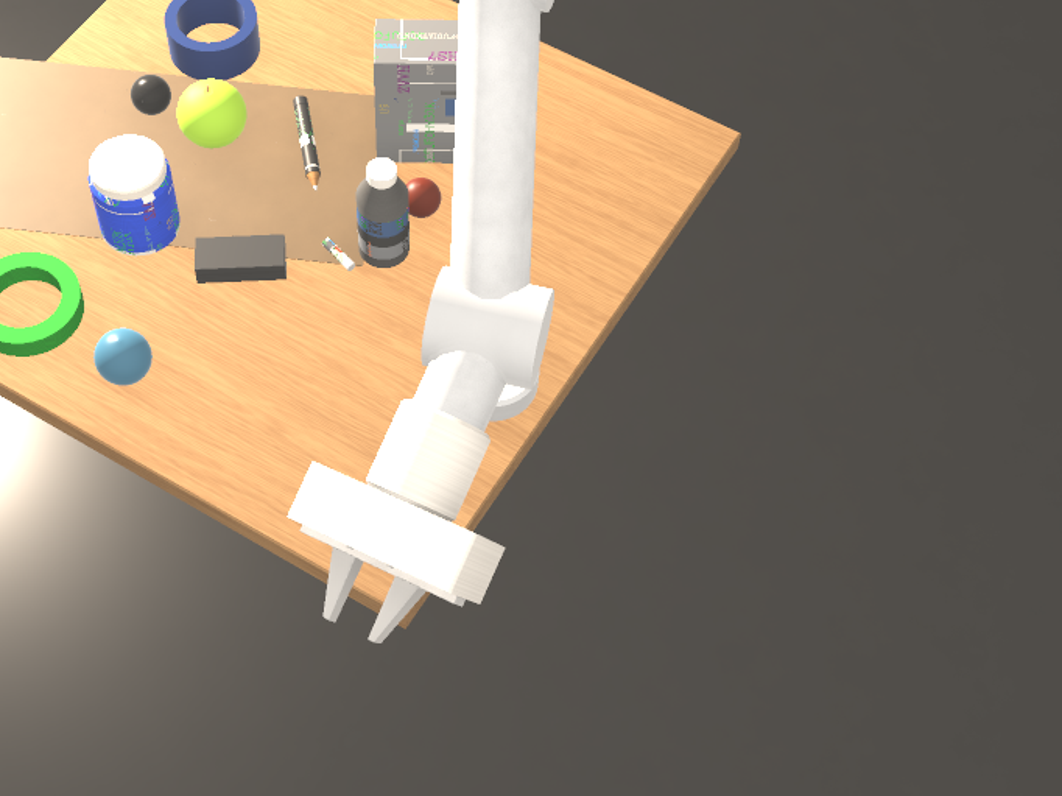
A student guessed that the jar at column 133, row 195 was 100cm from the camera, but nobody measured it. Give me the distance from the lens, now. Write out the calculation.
Real size ≈ 8.1 cm
Edges: (94, 205), (172, 185)
Apparent size = √((172 - 94)² + (205 - 185)²) = 81 px
Focal length ≈ 1750 px
Depth = focal length · real size / apparent size = 1750 · 8.1 / 81 = 175.0 cm
